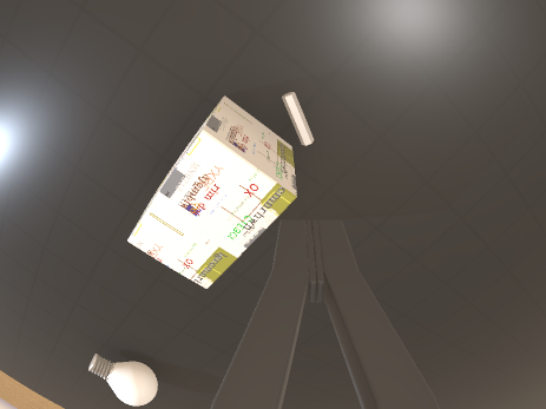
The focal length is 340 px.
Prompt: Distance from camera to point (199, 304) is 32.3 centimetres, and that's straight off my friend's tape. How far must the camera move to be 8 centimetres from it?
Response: 24.3 centimetres

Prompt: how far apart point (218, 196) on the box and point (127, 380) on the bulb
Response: approx. 30.9 centimetres

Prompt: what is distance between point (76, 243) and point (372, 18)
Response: approx. 31.2 centimetres

